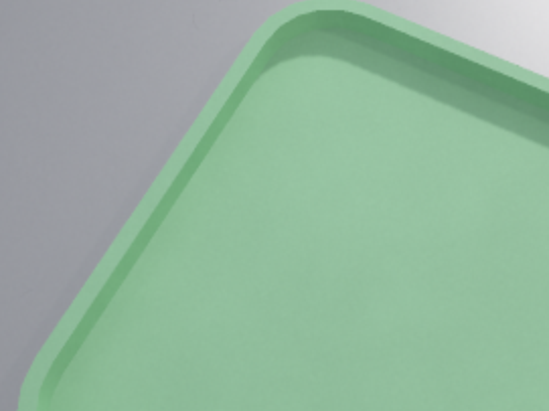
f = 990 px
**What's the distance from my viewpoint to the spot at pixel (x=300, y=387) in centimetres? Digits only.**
20.9

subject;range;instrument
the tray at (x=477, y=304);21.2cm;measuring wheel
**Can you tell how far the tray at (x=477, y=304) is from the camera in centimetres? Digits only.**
21.2

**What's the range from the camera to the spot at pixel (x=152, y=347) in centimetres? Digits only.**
21.6

